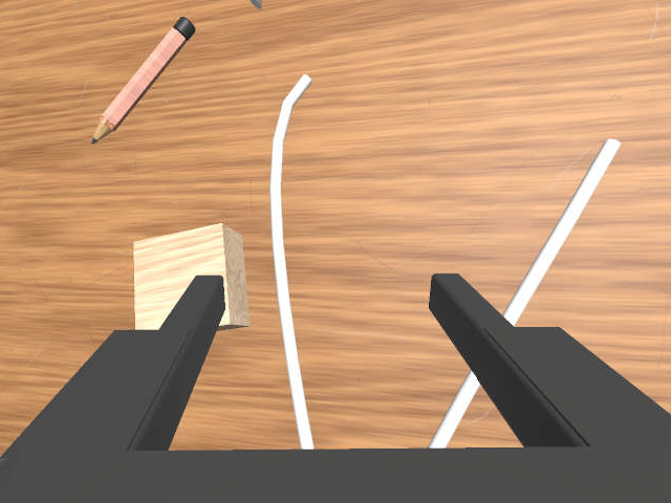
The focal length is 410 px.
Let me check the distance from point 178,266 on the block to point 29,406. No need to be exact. roughly 12 centimetres
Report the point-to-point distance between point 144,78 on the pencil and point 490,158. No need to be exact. roughly 19 centimetres
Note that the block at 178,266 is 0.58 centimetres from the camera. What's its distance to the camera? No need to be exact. About 18 centimetres, going by the photo. Is 0.58 centimetres a typo?
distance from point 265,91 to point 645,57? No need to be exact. roughly 18 centimetres
